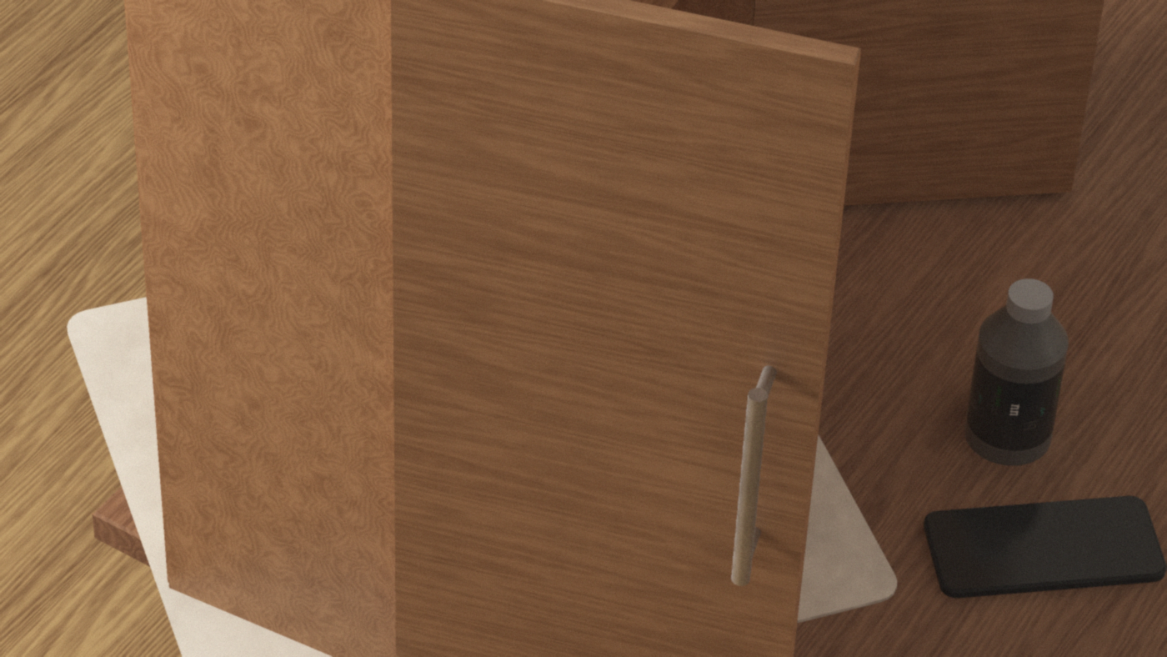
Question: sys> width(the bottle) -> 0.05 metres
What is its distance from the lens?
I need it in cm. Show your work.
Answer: Real size ≈ 5.0 cm (from the question)
Edges: (973, 364), (1061, 379)
Size in the image = √((1061 − 973)² + (379 − 364)²) = 89 px
Focal length ≈ 3600 px
Depth = focal length × real size / size in the image = 3600 × 5.0 / 89 = 202.2 cm
